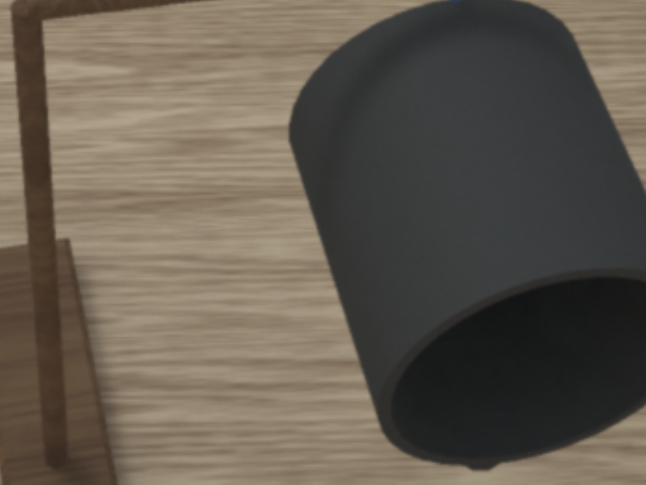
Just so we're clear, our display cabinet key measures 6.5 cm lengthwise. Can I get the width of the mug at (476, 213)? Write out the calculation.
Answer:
Depth ≈ 42.4 cm
Endpoints: (333, 279), (637, 178)
Apparent span = √((637 − 333)² + (279 − 178)²) = 320 px
Focal length ≈ 1950 px
Actual span = depth × apparent span / focal length = 42.4 × 320 / 1950 = 7.0 cm
